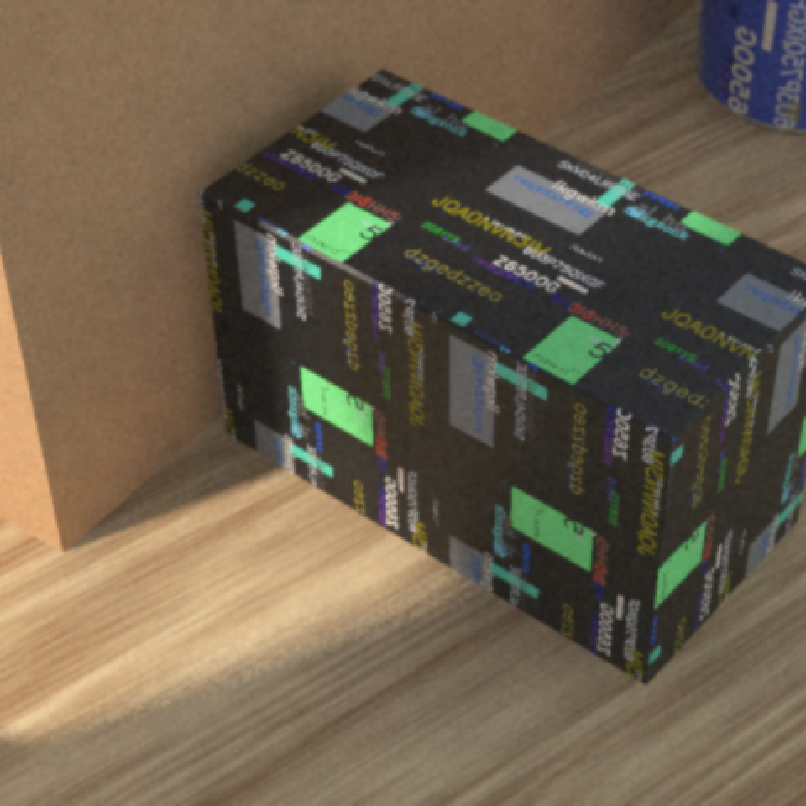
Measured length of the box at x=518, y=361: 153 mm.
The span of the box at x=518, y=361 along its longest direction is 153 mm.
